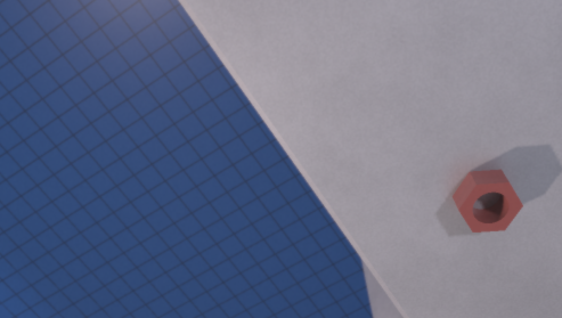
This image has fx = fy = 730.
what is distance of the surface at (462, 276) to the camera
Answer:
Estimated at 9.2 inches.
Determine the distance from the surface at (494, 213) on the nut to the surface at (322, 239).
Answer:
Roughly 39.6 inches.
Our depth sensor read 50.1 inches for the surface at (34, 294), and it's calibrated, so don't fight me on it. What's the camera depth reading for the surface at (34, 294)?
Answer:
It's 50.1 inches, as stated.
